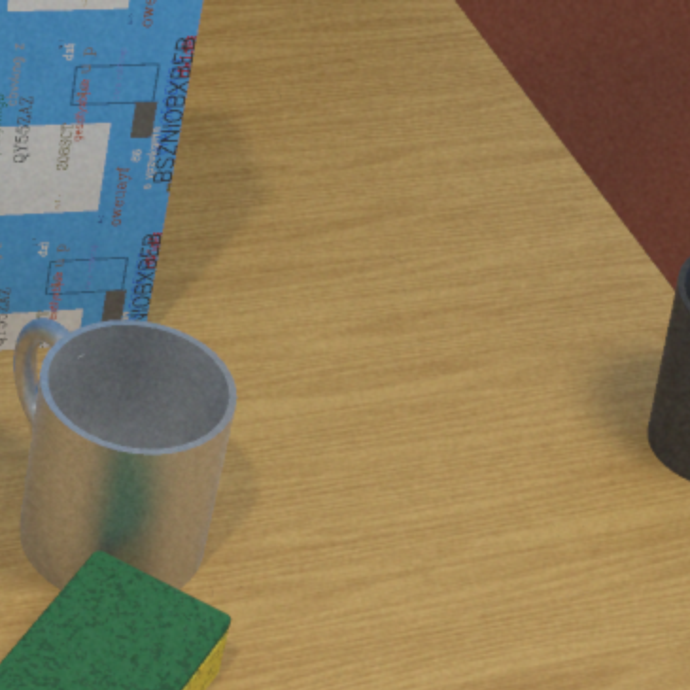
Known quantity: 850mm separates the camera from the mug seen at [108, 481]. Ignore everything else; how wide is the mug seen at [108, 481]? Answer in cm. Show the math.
Distance ≈ 85.0 cm (as stated)
Endpoints: (29, 453), (224, 453)
Apparent size = 224 - 29 = 195 px
Focal length ≈ 2260 px
Real size = distance · apparent size / focal length = 85.0 · 195 / 2260 = 7.3 cm
